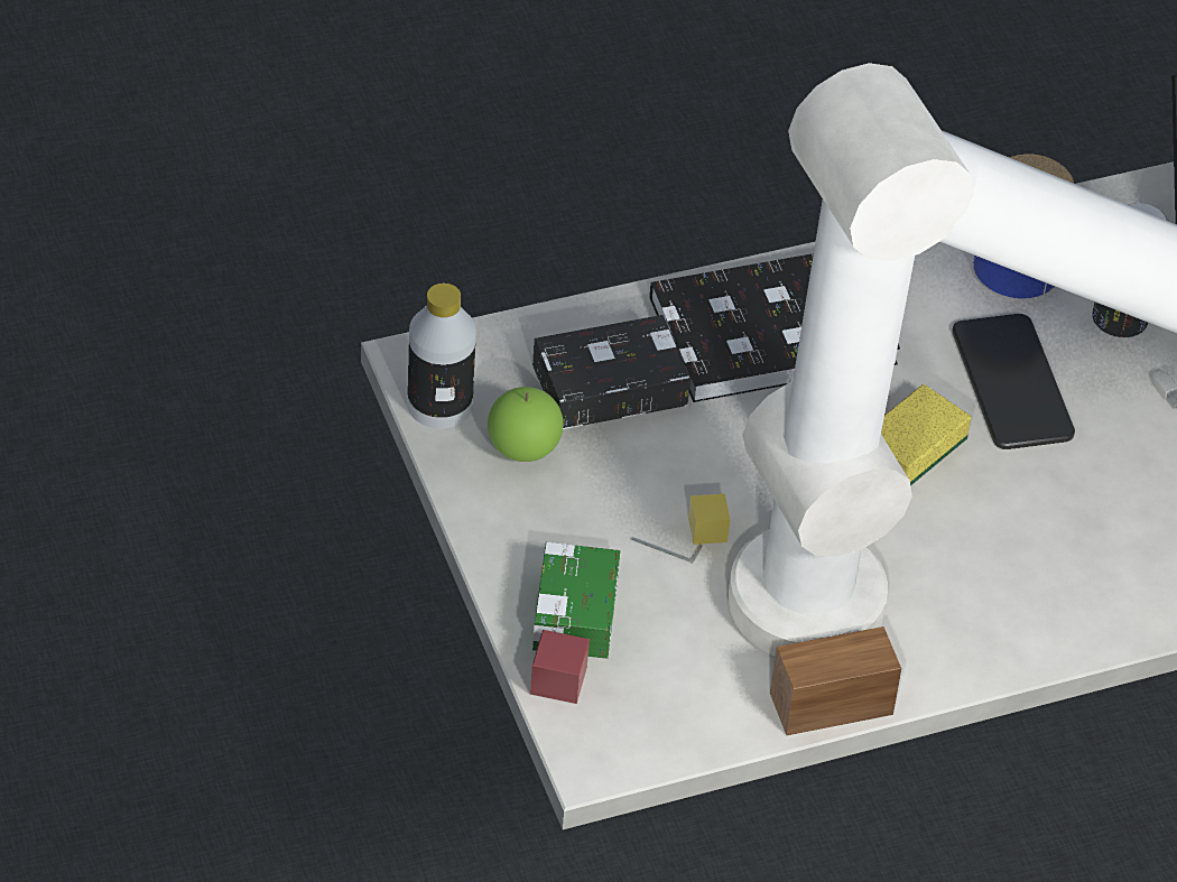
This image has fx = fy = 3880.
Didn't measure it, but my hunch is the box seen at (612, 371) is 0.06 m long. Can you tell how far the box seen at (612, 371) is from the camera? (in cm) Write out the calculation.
True span ≈ 13.2 cm
Endpoints: (541, 385), (681, 358)
Apparent span = √((681 − 541)² + (385 − 358)²) = 143 px
Distance from the camera = focal length × true span ÷ apparent span = 3880 × 13.2 ÷ 143 = 358.2 cm
